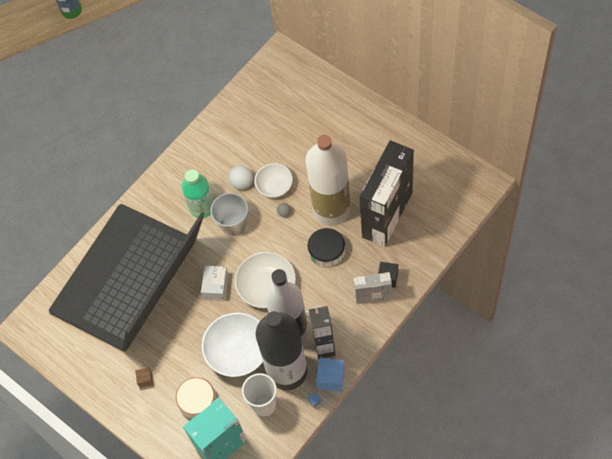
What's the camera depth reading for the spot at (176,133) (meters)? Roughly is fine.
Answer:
3.8 metres
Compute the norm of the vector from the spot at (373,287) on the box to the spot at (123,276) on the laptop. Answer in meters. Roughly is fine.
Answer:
0.6 metres
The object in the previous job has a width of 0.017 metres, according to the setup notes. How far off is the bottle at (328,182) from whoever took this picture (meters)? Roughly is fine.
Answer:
2.4 metres
